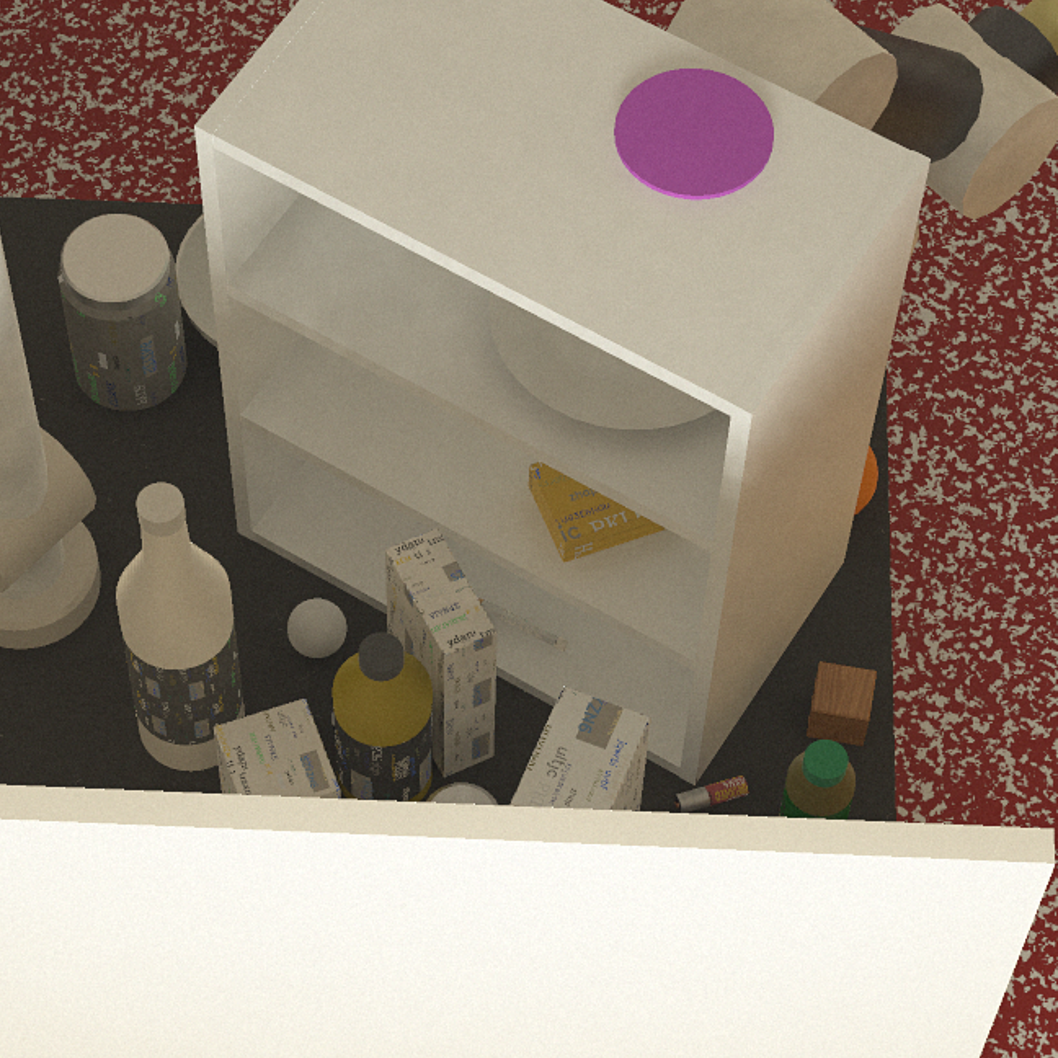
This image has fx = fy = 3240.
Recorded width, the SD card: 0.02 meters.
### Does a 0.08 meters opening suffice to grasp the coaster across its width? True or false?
false

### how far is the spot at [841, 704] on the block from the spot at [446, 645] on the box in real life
0.31 meters

